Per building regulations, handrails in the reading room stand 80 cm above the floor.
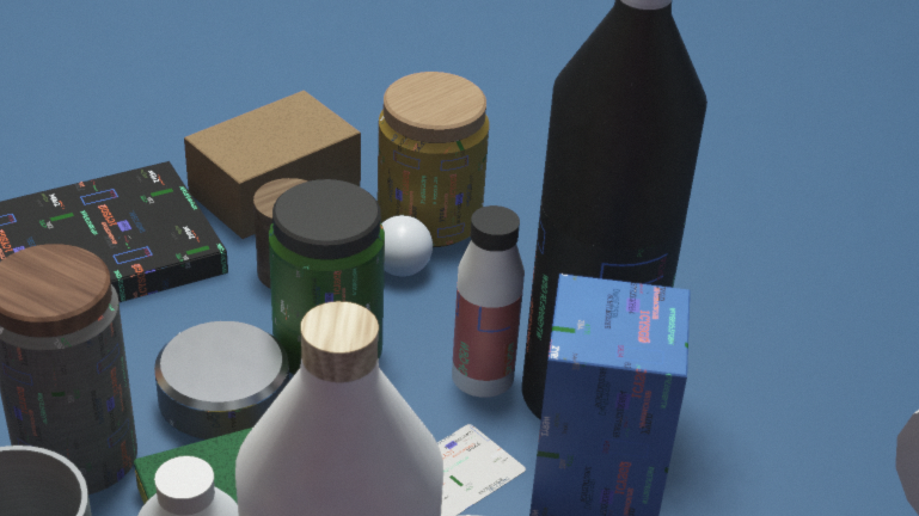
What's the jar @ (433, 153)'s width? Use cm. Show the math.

Distance ≈ 110.7 cm
Edges: (378, 156), (485, 161)
Size in pixels = sqrt((485 - 378)^2 + (161 - 156)^2) = 107 px
Focal length ≈ 1550 px
Real size = distance * size in pixels / focal length = 110.7 * 107 / 1550 = 7.6 cm
